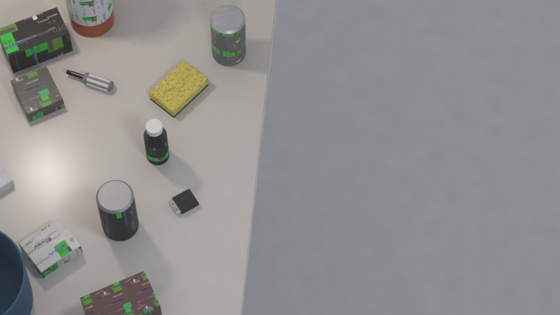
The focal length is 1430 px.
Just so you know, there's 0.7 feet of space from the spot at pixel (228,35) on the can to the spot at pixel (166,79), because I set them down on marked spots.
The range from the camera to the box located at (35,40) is 12.3 feet.
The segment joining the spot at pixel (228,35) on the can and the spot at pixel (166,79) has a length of 0.7 feet.
